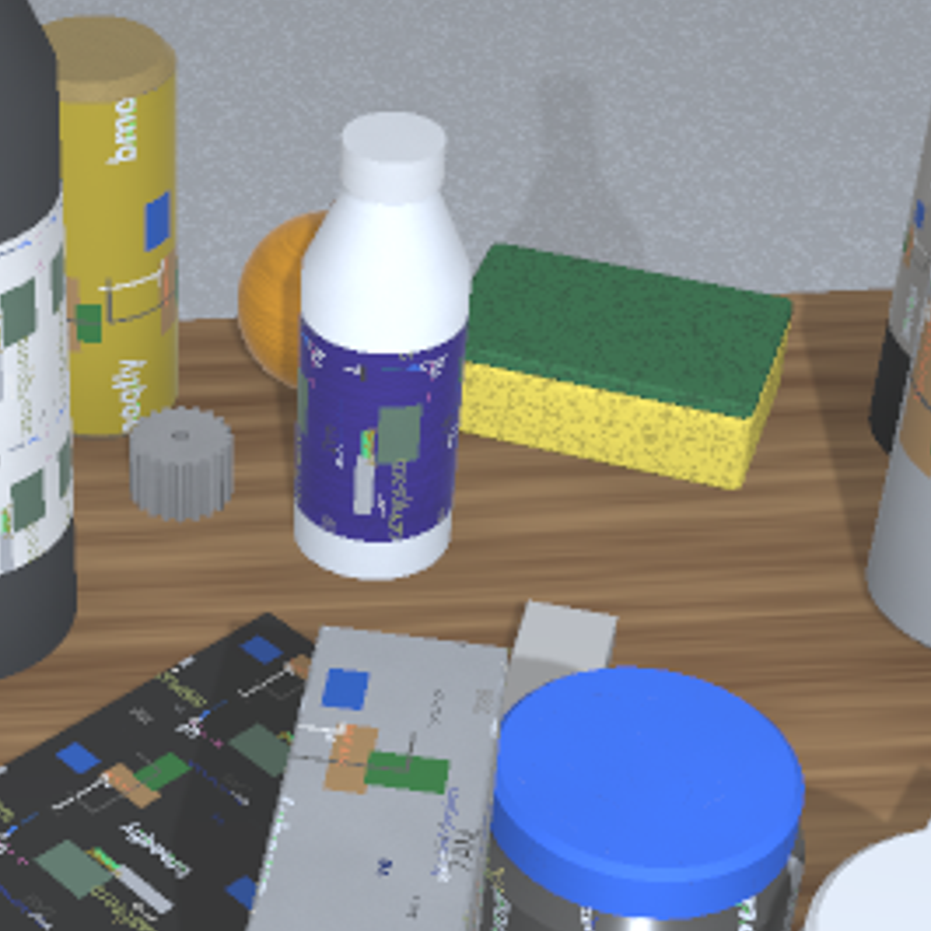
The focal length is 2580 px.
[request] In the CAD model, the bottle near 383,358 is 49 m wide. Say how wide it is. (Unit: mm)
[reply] It looks closer to 49 millimeters, so I'd double-check that 49 m.
